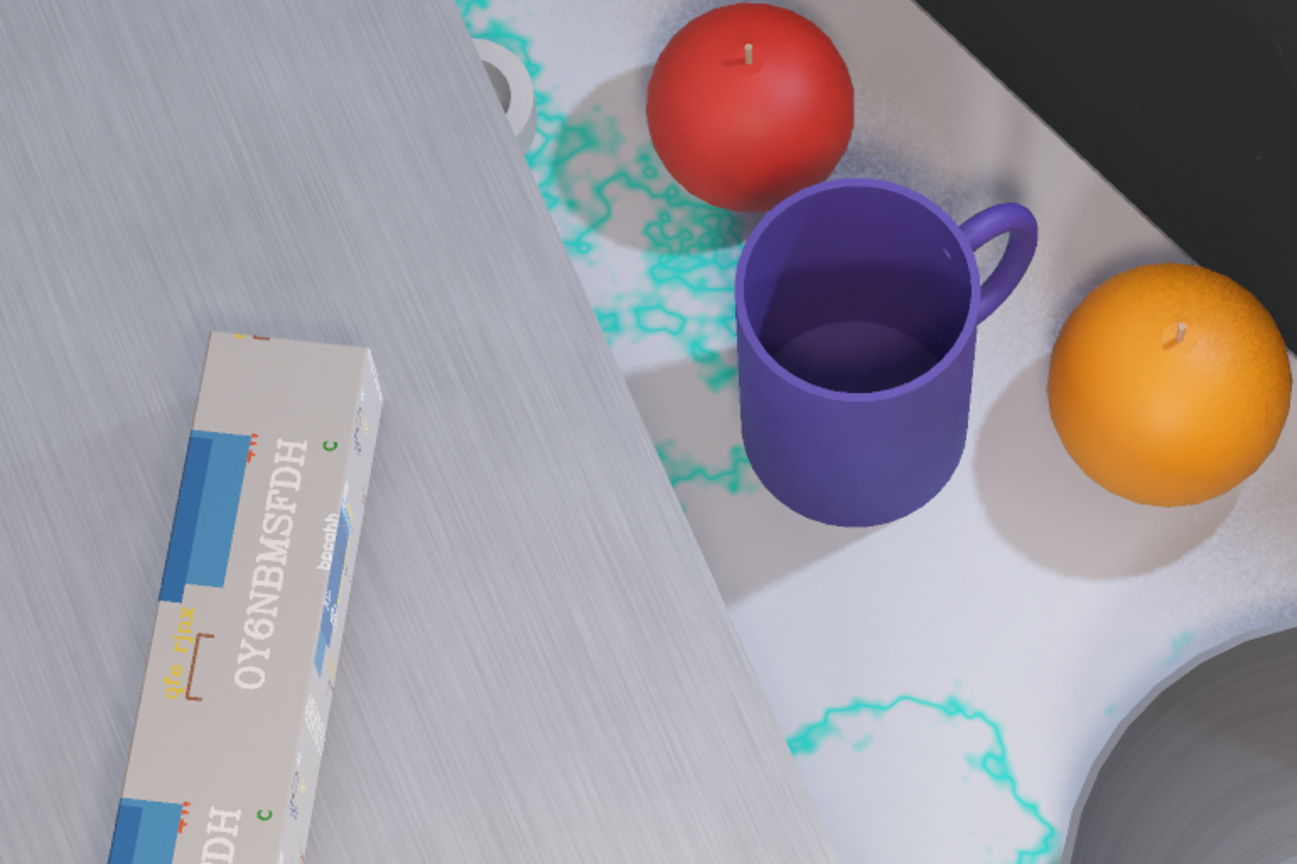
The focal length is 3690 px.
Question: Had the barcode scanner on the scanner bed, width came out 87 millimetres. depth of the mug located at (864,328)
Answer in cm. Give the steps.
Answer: Physical size ≈ 8.3 cm
Opposite edges: (736, 297), (971, 381)
Apparent size = √((971 − 736)² + (381 − 297)²) = 250 px
Depth = focal length × physical size / apparent size = 3690 × 8.3 / 250 = 122.5 cm
